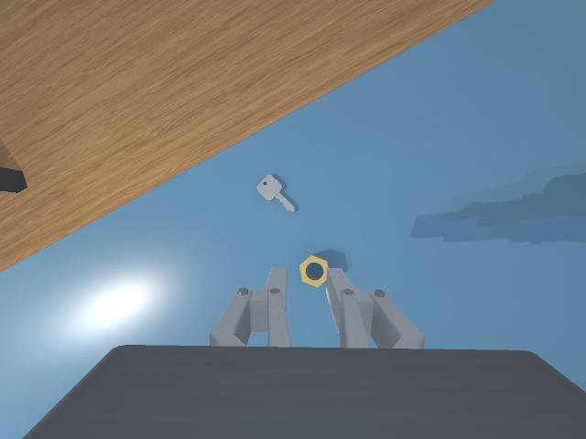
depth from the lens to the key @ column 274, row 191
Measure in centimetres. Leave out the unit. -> 23.4
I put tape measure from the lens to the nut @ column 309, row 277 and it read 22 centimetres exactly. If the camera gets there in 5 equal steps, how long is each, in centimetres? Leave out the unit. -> 4.4
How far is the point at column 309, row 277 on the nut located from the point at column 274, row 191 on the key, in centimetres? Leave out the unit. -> 9.1
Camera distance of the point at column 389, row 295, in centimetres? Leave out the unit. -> 21.6
